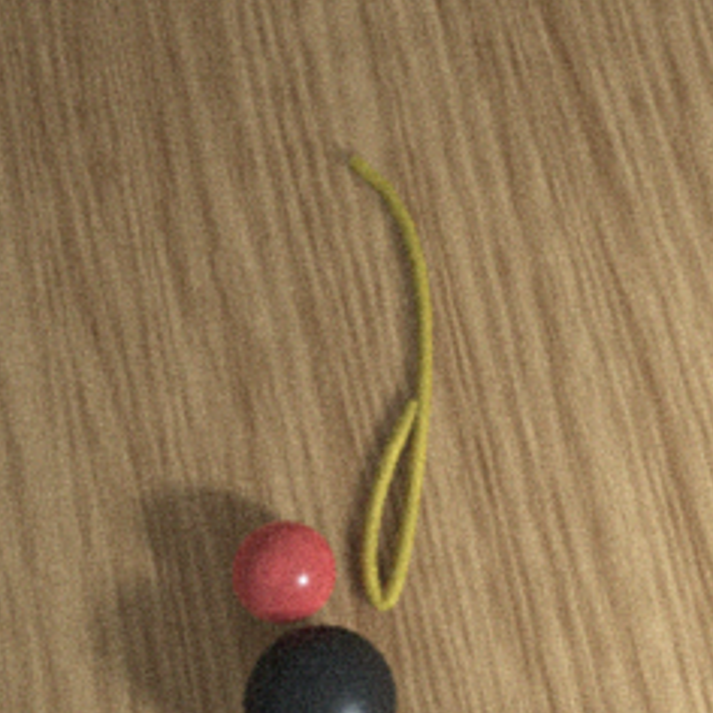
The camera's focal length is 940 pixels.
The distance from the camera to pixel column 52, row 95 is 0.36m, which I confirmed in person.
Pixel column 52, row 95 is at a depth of 0.36m.
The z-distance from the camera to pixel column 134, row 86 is 0.356m.
